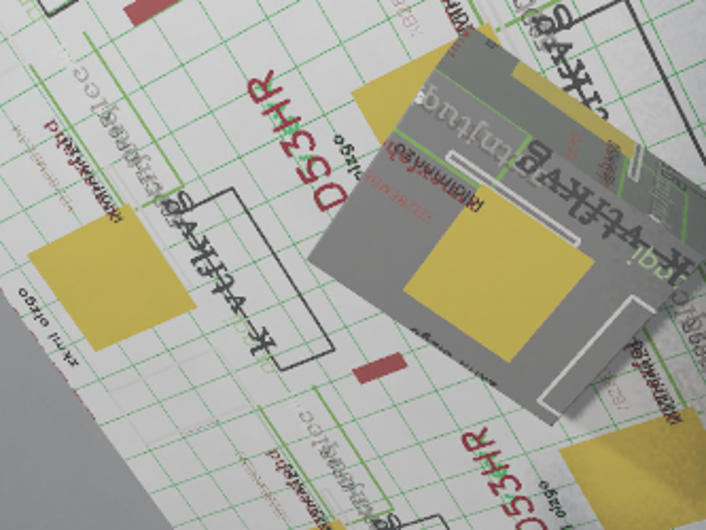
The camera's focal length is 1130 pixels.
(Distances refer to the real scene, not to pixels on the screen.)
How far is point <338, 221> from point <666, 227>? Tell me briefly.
approx 10.1 centimetres
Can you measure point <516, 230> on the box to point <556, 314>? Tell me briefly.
The distance is about 3.1 centimetres.
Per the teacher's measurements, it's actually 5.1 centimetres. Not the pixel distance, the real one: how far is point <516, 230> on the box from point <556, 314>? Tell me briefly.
It comes to 5.1 centimetres.
